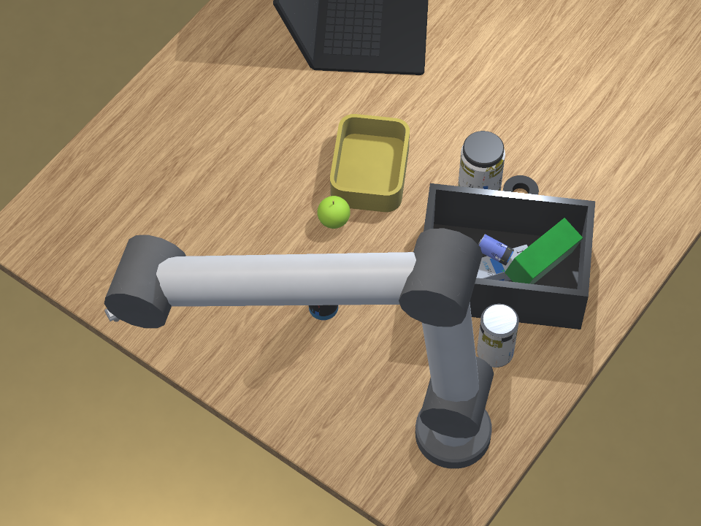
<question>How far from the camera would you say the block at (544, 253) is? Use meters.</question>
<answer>around 2.93 m</answer>
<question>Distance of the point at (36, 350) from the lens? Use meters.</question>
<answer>around 3.76 m</answer>
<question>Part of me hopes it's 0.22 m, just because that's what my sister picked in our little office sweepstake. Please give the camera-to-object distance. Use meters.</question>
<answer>around 3.76 m</answer>
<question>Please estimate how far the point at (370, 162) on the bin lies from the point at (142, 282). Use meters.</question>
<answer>around 0.79 m</answer>
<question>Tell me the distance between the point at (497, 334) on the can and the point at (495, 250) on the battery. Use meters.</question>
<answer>around 0.2 m</answer>
